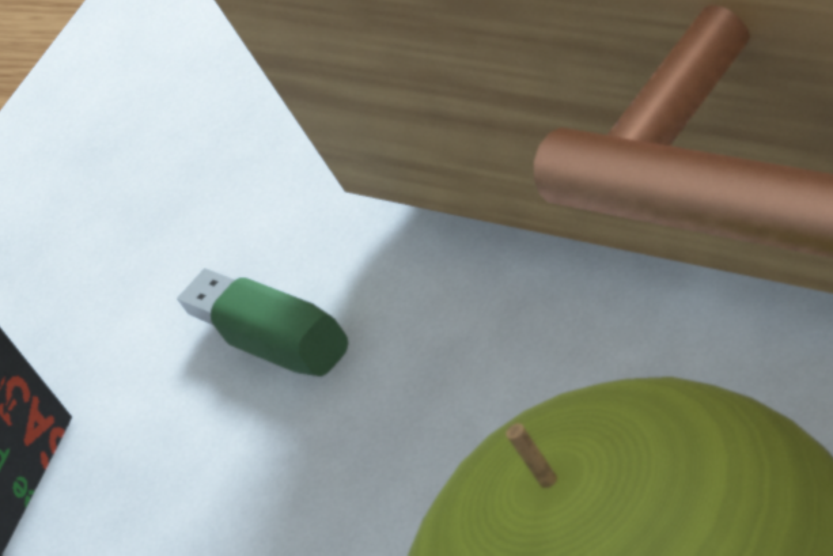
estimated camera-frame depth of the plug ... 546mm
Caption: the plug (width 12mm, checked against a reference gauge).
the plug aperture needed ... 12mm
